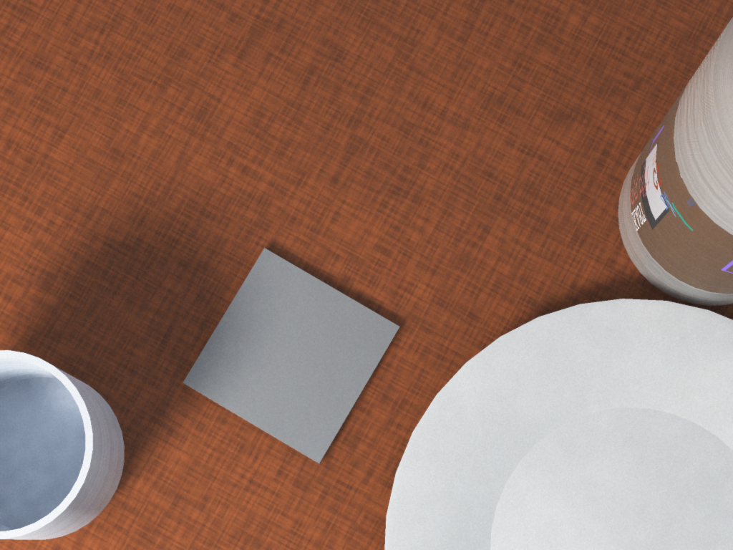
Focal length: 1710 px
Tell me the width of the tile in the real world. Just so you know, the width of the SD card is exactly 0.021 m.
approx. 0.075 m

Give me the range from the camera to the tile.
approx. 0.804 m

